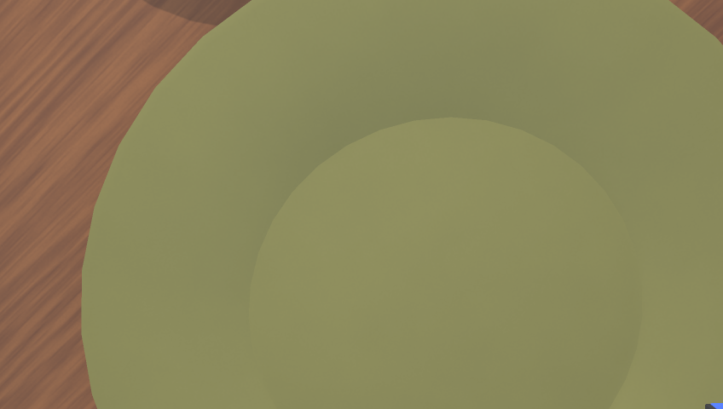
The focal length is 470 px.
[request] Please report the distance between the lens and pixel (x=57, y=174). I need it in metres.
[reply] 0.162 m
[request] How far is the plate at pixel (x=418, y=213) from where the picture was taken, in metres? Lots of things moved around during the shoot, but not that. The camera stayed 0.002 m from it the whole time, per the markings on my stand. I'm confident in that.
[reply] 0.002 m can't be right. It looks like about 0.162 m.
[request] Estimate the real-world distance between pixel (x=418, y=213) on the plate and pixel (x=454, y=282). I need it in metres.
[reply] 0.028 m
